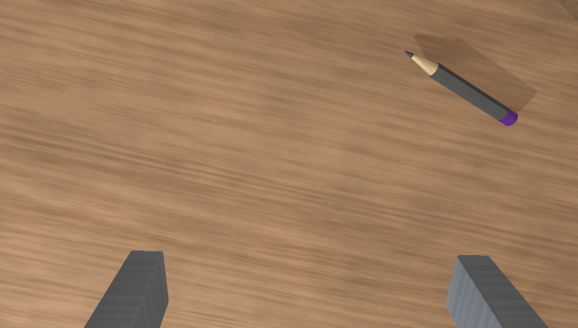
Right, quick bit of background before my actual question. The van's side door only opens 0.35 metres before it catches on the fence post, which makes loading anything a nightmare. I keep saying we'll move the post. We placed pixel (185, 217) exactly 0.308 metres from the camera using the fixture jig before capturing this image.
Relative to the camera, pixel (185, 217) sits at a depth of 0.308 metres.
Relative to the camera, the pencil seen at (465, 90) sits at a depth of 0.273 metres.
